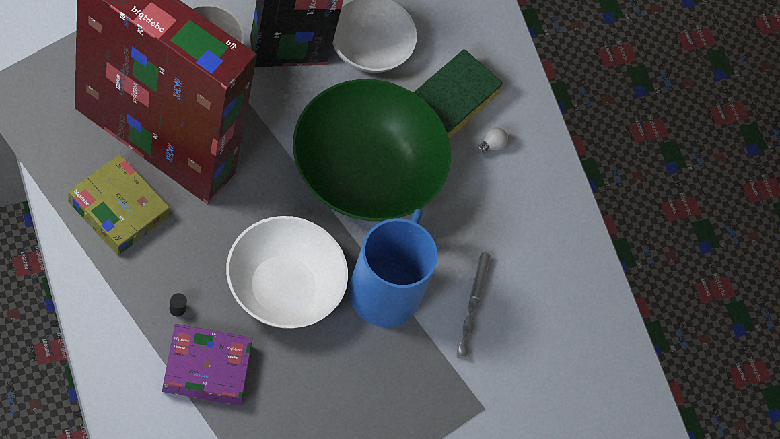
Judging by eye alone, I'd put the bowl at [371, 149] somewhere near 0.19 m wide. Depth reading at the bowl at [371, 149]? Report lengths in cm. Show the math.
Real size ≈ 17.6 cm
Endpoints: (316, 94), (426, 204)
Size in pixels = √((426 − 316)² + (204 − 94)²) = 156 px
Focal length ≈ 1910 px
Distance = focal length × real size / size in pixels = 1910 × 17.6 / 156 = 215.5 cm
